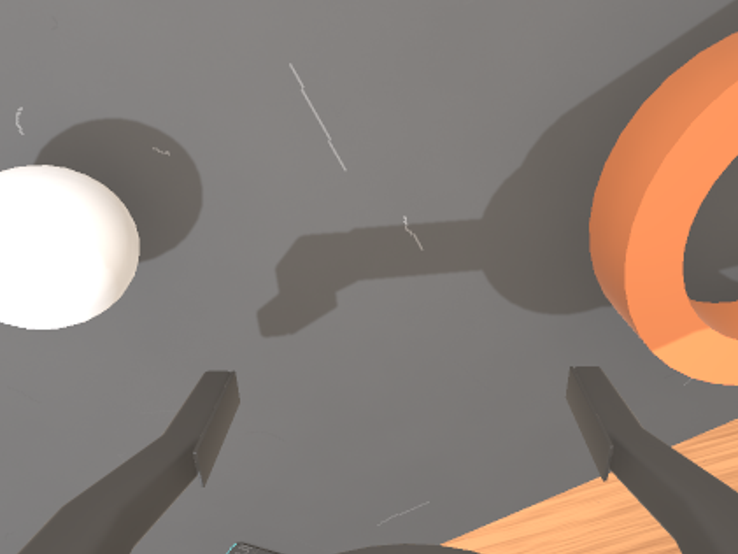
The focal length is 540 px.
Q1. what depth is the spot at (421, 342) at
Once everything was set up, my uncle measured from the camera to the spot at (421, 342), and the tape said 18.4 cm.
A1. 18.4 cm

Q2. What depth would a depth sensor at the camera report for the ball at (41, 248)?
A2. 12.1 cm

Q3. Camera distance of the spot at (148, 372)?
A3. 18.3 cm

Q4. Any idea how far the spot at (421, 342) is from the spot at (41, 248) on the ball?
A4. 11.2 cm

